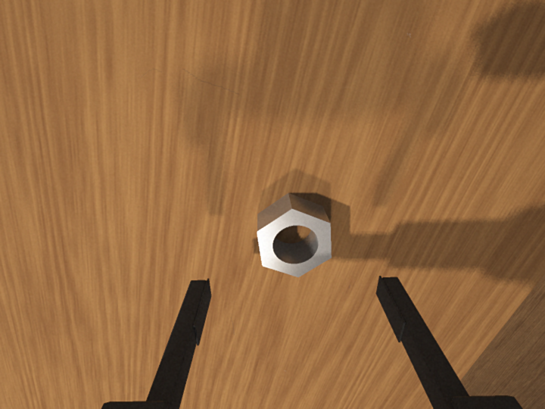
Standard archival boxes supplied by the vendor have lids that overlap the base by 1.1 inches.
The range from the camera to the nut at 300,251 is 6.6 inches.
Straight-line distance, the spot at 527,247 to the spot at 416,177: 3.9 inches.
